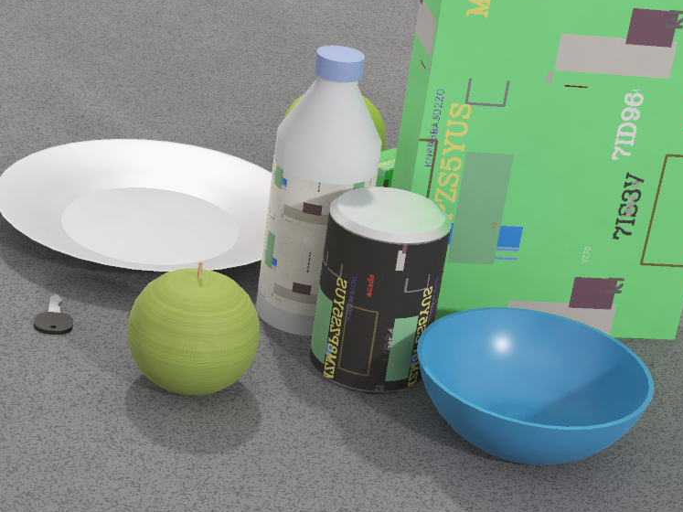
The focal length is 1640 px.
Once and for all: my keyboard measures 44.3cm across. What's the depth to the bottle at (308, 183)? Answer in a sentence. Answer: The bottle at (308, 183) has a depth from the camera of 101.4cm.
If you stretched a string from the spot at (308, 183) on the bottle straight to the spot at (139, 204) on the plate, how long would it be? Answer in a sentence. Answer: The direct distance between the spot at (308, 183) on the bottle and the spot at (139, 204) on the plate works out to 22.2cm.
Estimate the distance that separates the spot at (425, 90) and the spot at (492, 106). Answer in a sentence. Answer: As the crow flies, the spot at (425, 90) to the spot at (492, 106) is 4.4cm.
